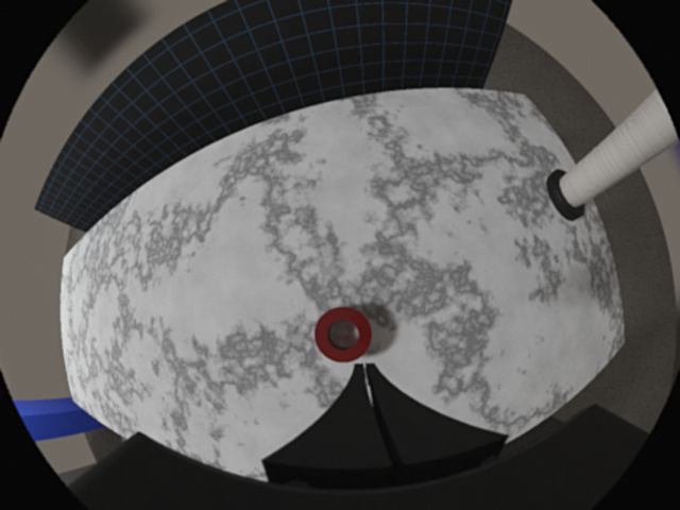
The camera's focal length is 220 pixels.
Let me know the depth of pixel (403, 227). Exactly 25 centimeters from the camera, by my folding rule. It's 25 centimeters away.
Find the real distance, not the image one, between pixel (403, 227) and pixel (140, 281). 44 centimeters
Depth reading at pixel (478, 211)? Depth: 24.3 centimeters.
